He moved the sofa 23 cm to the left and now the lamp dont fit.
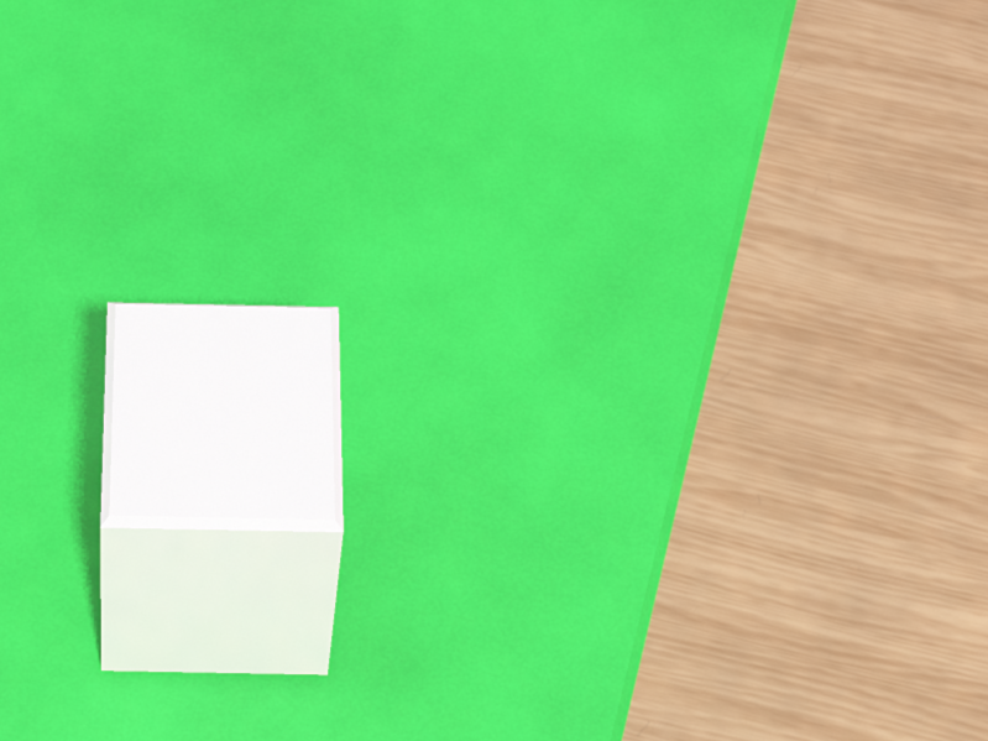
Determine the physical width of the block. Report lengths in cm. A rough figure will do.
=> About 4 cm.
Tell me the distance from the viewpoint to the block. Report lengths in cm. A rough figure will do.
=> Depth: 52 cm.
